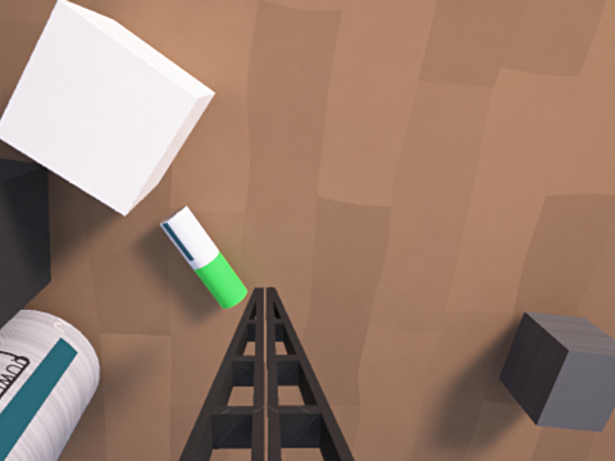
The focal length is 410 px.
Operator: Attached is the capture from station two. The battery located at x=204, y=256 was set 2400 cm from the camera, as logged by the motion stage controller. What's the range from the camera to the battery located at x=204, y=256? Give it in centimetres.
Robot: About 18.1 cm, going by the photo. Is 2400 cm a typo?
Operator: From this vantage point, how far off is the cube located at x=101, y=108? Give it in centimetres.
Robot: About 12.4 cm.
